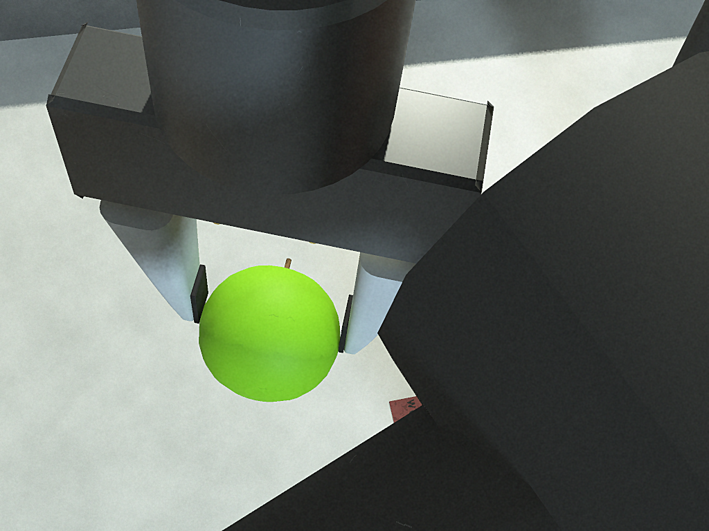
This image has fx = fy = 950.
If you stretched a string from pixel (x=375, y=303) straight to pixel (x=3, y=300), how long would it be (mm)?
545
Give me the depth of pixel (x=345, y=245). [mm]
321
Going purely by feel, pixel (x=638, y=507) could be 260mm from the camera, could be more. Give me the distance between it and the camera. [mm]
151
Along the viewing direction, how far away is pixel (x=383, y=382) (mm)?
776
